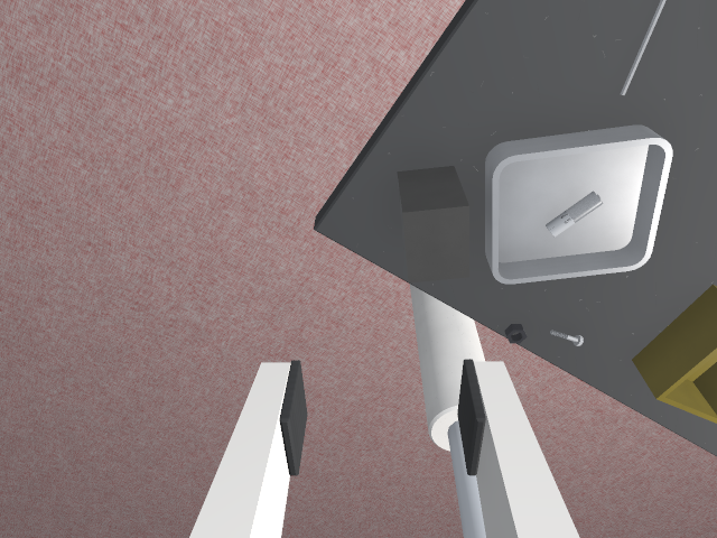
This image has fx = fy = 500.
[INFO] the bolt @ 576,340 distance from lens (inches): 21.1
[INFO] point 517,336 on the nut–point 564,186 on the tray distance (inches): 7
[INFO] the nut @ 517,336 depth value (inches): 21.3
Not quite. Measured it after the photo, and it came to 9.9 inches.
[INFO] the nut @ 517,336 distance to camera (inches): 9.9
